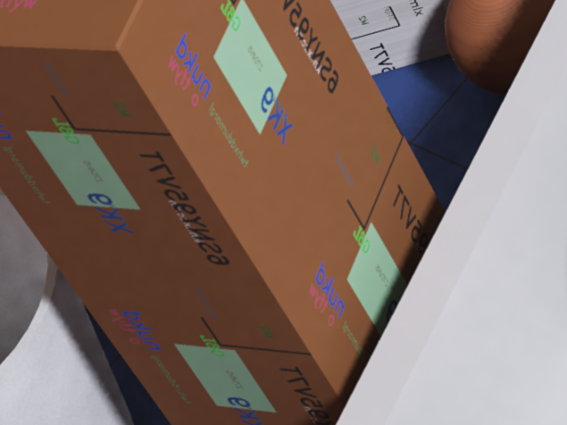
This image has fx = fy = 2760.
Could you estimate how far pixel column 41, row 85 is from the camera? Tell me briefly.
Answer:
Maybe 666 millimetres.
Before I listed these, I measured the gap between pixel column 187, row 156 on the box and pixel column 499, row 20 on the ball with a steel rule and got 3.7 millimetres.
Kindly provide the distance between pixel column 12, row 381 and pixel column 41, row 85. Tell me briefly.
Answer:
I get 131 millimetres.
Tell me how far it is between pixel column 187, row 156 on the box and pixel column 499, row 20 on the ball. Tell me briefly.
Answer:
3.7 millimetres can't be right. It looks like about 201 millimetres.
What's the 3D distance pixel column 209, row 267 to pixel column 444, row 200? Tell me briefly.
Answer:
Just about 166 millimetres.
